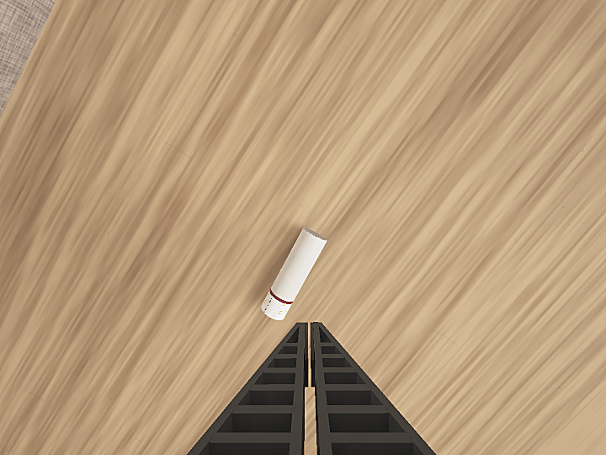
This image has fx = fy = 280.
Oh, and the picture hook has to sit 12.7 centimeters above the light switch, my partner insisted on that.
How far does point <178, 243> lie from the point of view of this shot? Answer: Approximately 15.7 centimeters.
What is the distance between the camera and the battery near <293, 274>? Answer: Maybe 14.2 centimeters.
